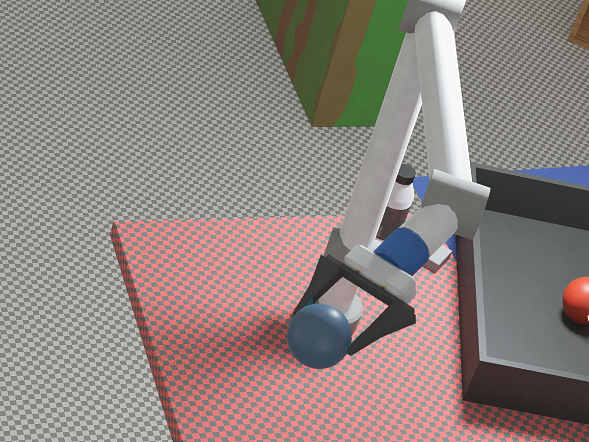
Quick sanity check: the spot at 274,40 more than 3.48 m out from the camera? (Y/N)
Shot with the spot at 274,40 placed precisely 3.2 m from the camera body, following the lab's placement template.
N.
